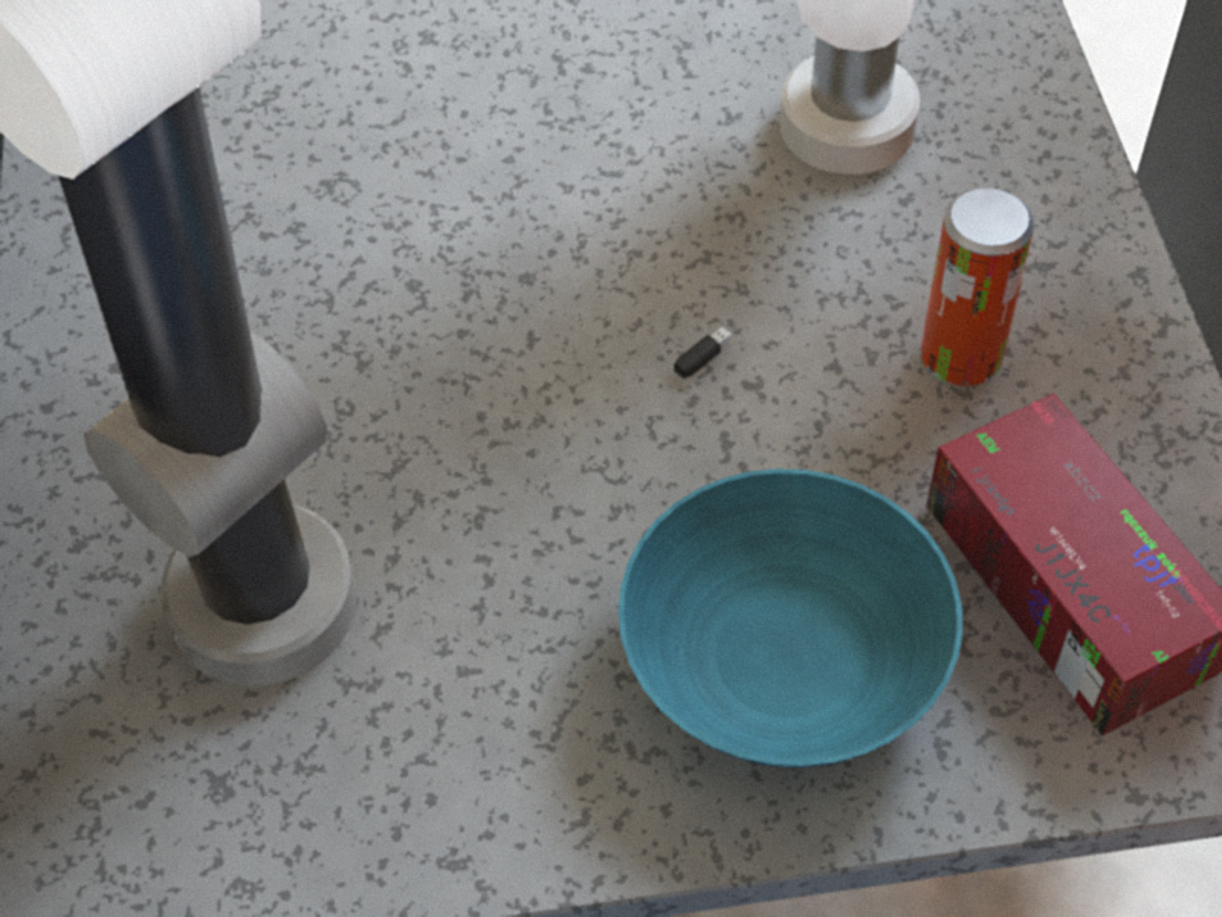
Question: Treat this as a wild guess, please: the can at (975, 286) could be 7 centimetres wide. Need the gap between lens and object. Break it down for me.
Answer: Physical size ≈ 5.1 cm
Opposite edges: (933, 278), (1016, 296)
Size in the image = √((1016 - 933)² + (296 - 278)²) = 85 px
Focal length ≈ 1860 px
Distance = focal length · physical size / size in the image = 1860 · 5.1 / 85 = 111.6 cm
